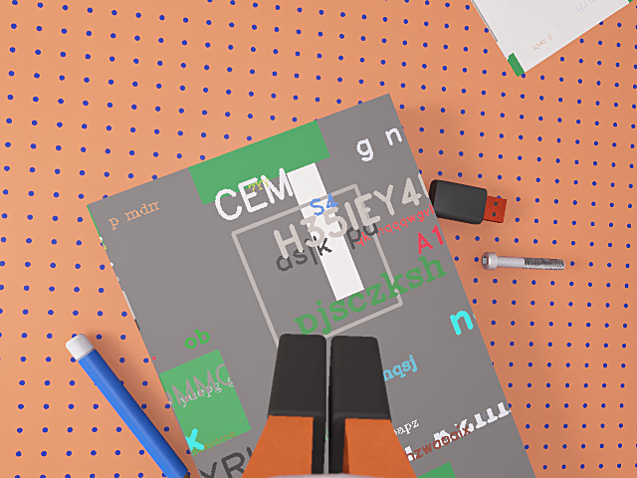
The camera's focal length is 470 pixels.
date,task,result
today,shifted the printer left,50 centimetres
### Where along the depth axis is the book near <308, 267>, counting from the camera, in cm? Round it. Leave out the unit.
21

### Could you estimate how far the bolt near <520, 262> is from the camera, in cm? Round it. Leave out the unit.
24

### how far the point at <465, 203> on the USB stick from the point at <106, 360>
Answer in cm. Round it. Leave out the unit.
19

